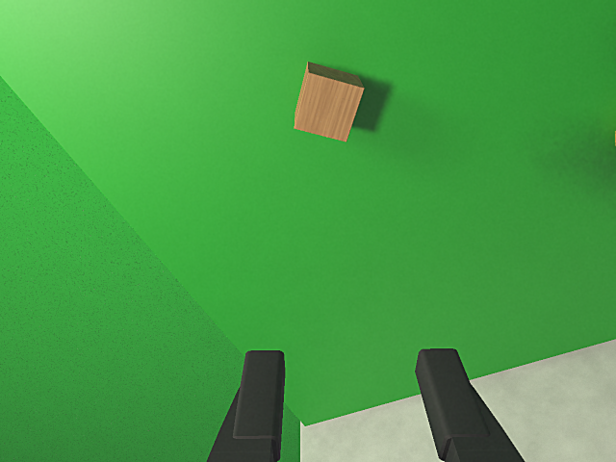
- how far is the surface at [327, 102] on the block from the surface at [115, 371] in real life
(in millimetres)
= 1661
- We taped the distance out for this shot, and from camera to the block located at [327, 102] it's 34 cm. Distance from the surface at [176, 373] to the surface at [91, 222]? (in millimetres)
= 755
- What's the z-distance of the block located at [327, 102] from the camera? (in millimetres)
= 340
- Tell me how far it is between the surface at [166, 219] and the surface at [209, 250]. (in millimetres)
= 62
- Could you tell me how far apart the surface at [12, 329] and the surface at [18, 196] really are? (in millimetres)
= 619
